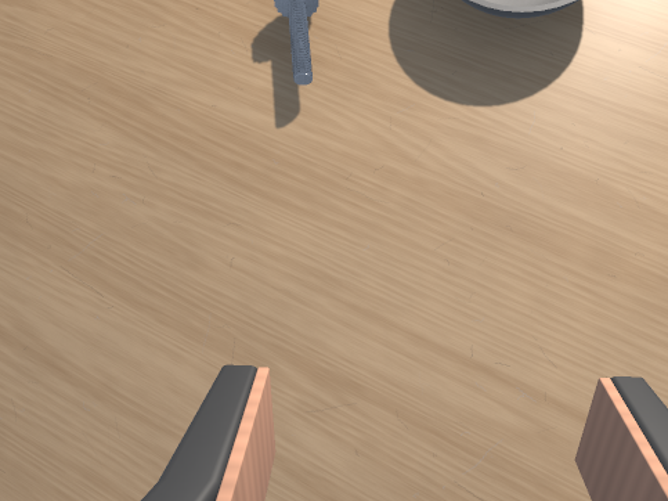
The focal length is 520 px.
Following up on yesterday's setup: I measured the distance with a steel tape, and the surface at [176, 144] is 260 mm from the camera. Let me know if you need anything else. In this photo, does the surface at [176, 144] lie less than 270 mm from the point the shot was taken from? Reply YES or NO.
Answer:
YES
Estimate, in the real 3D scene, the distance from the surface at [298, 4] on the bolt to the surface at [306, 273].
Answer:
129 mm
